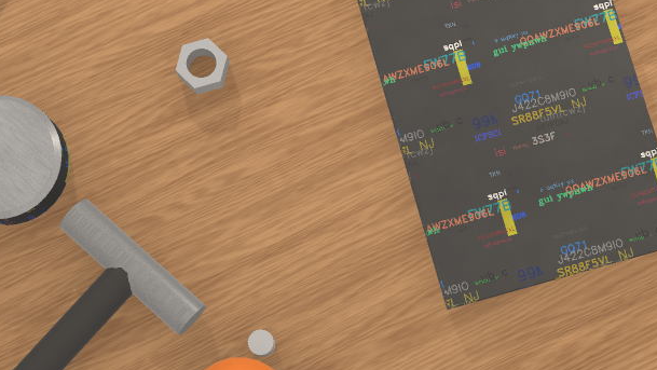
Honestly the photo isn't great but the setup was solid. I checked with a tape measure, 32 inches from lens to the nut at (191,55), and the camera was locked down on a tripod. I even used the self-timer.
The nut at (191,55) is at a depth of 32 inches.
